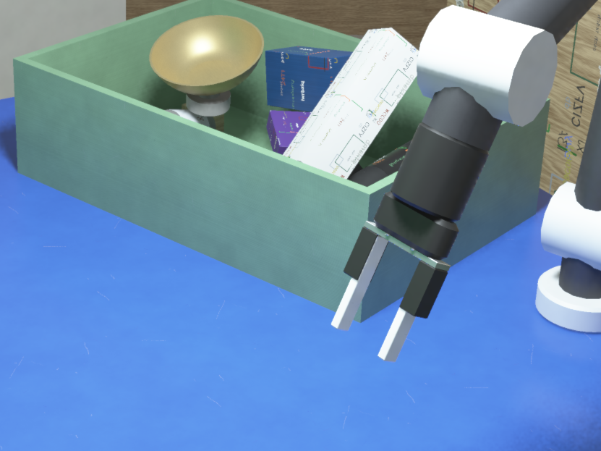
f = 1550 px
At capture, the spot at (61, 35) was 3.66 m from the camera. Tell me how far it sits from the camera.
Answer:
3.66 m
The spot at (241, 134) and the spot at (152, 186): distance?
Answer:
about 0.34 m
